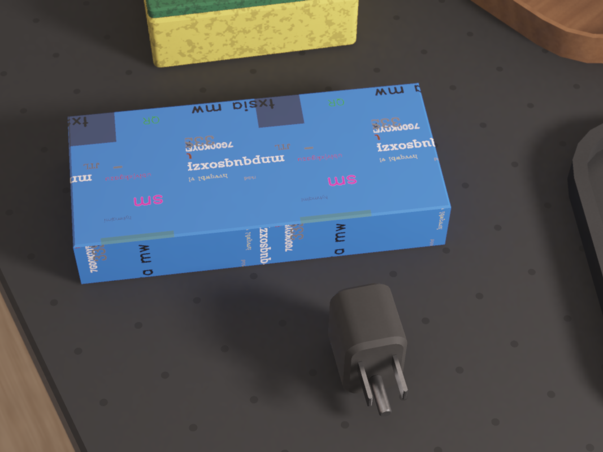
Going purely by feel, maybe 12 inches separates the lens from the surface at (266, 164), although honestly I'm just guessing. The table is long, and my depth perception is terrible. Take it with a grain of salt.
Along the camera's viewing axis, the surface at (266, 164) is 20 inches out.
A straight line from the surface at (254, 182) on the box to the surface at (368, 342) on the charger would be 3.5 inches long.
